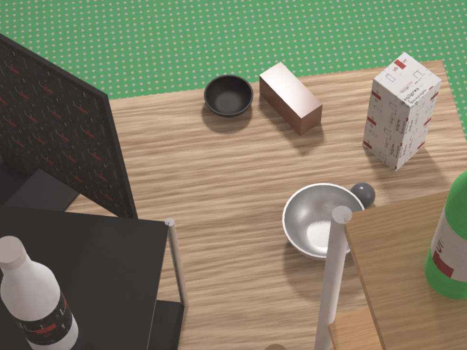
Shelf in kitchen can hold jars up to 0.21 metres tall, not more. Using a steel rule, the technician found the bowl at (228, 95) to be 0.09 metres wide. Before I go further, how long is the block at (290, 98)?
0.13 metres end to end.

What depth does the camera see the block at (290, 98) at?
Depth: 1.69 metres.

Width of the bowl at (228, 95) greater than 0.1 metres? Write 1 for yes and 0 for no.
0

